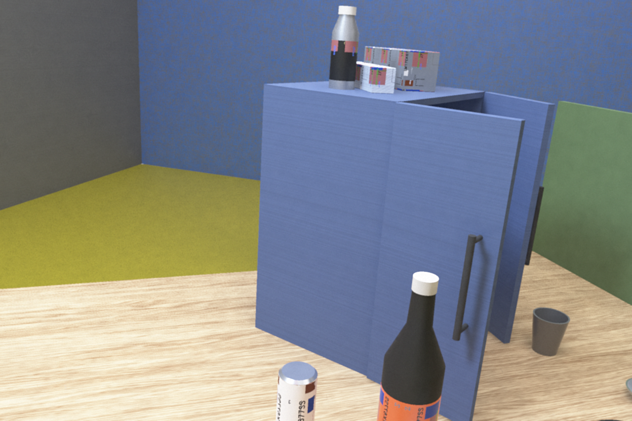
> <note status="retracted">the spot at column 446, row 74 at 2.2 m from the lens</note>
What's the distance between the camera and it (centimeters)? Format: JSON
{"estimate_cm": 397}
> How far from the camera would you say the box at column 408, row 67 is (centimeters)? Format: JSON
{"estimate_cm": 102.1}
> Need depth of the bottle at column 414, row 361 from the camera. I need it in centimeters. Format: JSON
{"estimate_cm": 66.2}
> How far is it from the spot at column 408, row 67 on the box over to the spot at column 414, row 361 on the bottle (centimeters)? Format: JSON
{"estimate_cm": 57.2}
